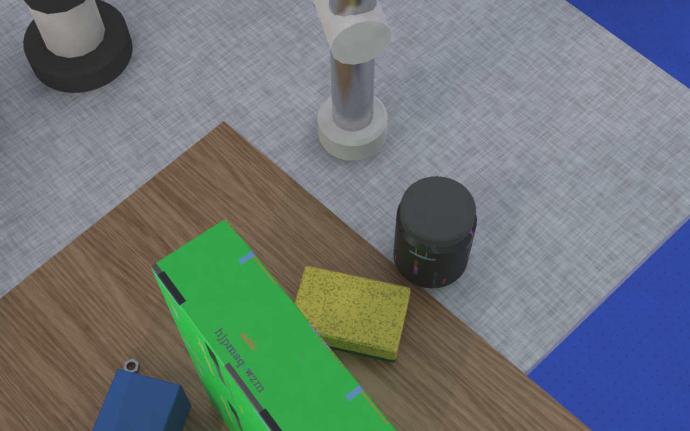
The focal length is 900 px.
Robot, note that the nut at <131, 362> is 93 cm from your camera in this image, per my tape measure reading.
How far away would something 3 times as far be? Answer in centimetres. 279
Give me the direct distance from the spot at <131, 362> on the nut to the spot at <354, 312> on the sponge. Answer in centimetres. 23.7
